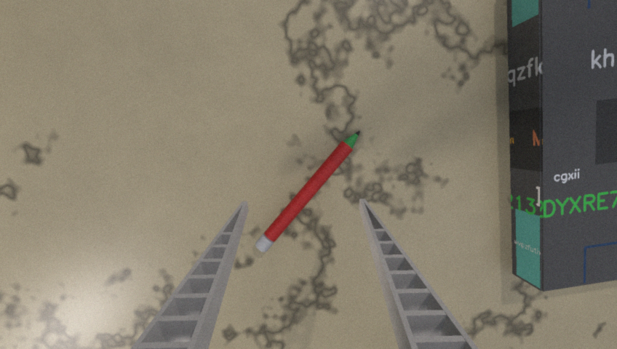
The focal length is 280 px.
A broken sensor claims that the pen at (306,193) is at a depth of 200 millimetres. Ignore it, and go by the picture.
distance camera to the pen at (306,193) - 175 millimetres
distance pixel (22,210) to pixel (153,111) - 100 millimetres
